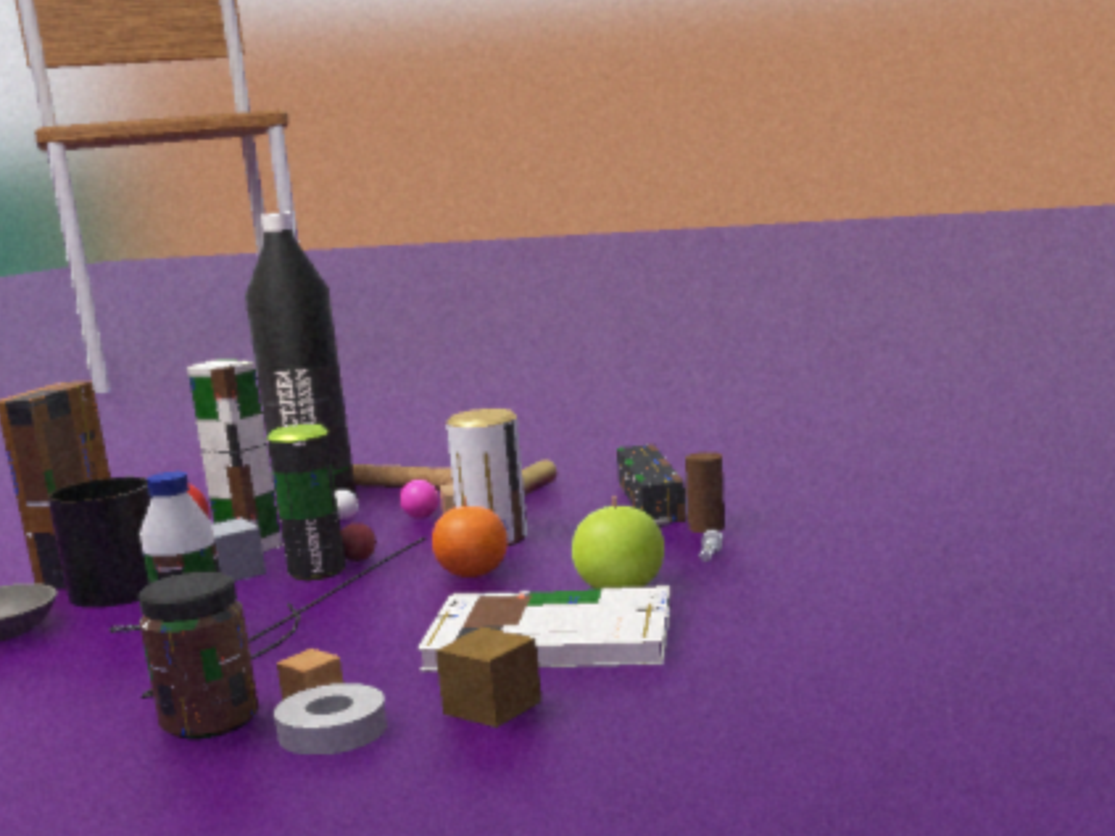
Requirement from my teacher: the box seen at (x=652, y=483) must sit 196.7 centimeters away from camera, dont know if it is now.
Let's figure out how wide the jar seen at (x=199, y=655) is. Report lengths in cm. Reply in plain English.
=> The span of the jar seen at (x=199, y=655) from edge to edge is 6.3 centimeters.
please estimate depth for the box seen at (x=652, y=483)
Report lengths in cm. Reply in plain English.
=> The camera is separated from the box seen at (x=652, y=483) by 127.7 centimeters.
